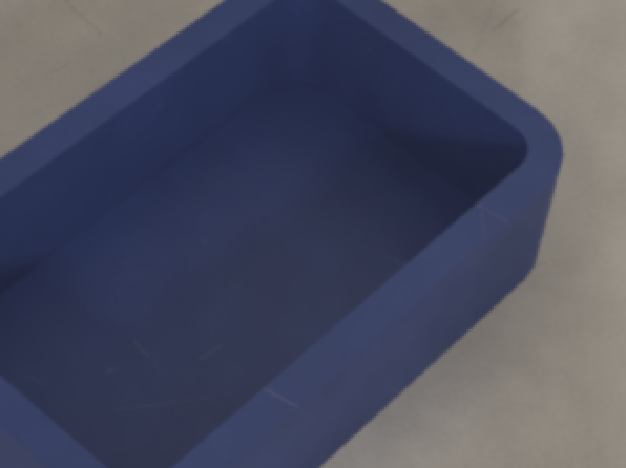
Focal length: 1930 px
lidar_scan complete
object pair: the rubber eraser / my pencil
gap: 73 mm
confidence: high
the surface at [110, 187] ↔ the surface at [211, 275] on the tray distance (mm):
30
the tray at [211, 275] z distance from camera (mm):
436
